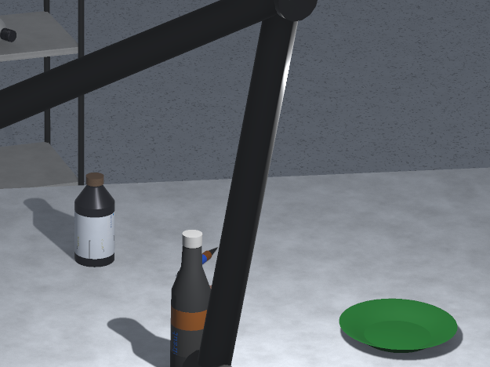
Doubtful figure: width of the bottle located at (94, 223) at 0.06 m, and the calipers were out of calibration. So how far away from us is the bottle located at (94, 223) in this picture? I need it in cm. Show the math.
Real span ≈ 6.6 cm
Opposite edges: (74, 219), (114, 219)
Span in the image = 114 − 74 = 40 px
Focal length ≈ 2490 px
Distance = focal length × real span ÷ span in the image = 2490 × 6.6 ÷ 40 = 410.9 cm
